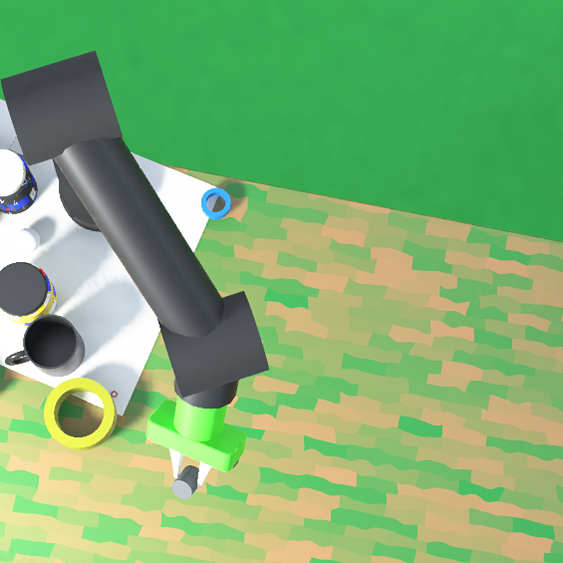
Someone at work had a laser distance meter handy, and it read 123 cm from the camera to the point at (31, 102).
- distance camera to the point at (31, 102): 123 cm
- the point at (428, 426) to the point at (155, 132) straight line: 93 cm
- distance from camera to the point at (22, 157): 180 cm
